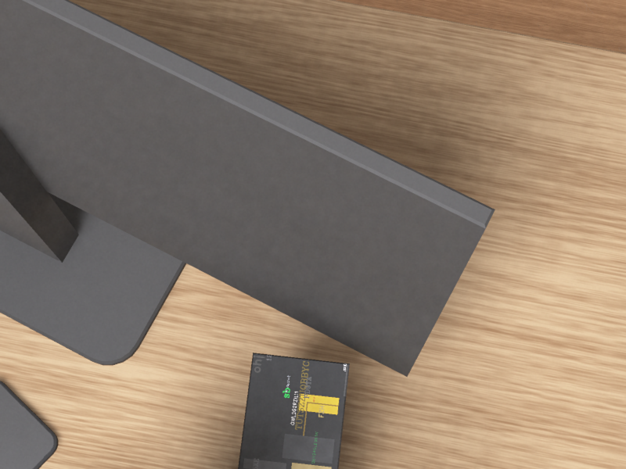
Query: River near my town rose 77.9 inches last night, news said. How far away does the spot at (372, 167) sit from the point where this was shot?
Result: The camera is 16.7 inches from the spot at (372, 167).
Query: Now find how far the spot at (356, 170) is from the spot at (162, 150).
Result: About 5.7 inches.
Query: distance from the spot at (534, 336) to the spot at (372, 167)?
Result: My estimate is 19.9 inches.
